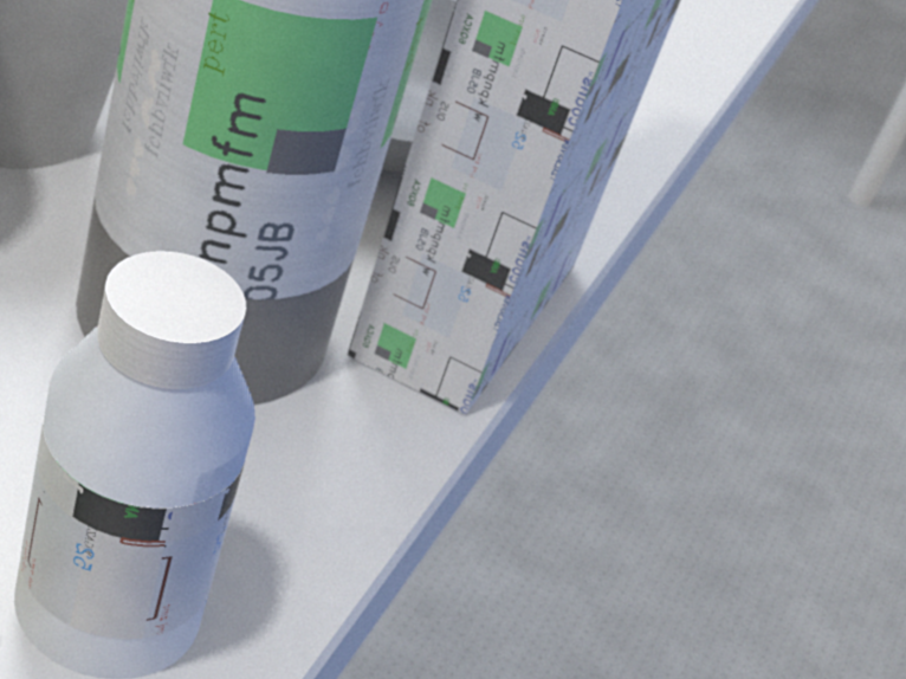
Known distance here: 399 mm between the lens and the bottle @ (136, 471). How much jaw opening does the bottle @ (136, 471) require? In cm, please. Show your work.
Distance = 39.9 cm (your figure)
Edge pixels: (39, 440), (237, 490)
Size in pixels = sqrt((237 - 39)^2 + (490 - 440)^2) = 204 px
Focal length: about 1800 px
Physical size = distance * size in pixels / focal length = 39.9 * 204 / 1800 = 4.5 cm
